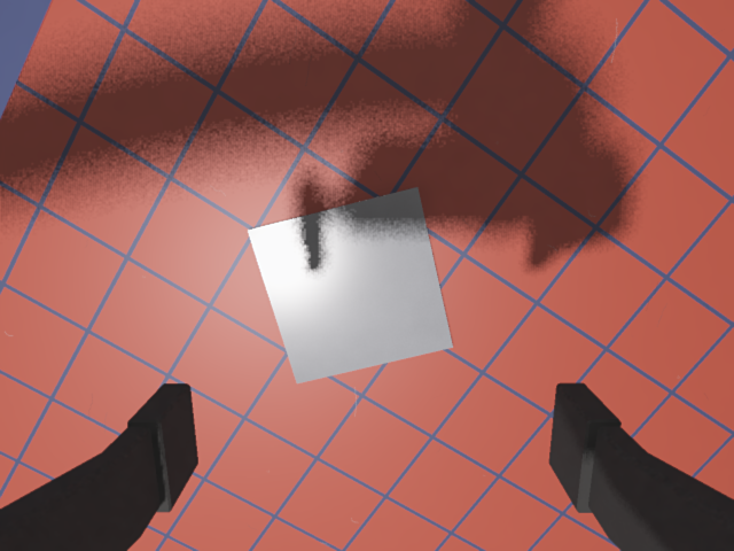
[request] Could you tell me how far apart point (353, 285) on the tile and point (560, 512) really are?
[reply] 19.2 cm.
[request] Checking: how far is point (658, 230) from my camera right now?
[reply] 24.1 cm.
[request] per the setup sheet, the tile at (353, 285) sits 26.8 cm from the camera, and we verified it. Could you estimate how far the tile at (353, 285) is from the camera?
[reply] 26.8 cm.
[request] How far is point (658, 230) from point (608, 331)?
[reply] 6.4 cm.
